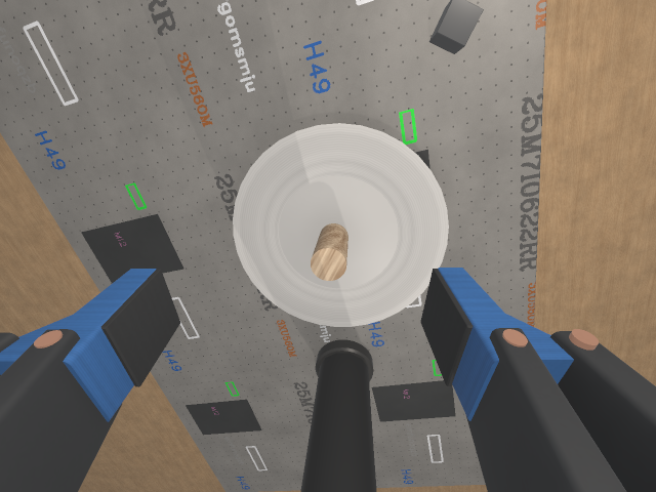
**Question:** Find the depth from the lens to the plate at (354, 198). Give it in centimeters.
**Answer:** 33.1 centimetres

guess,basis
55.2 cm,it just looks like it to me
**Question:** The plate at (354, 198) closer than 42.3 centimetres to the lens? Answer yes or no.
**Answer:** yes

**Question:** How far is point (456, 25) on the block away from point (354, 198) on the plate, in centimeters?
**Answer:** 18.3 centimetres

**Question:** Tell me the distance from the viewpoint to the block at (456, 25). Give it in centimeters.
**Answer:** 23.9 centimetres

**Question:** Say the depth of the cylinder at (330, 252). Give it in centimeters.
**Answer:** 27.3 centimetres

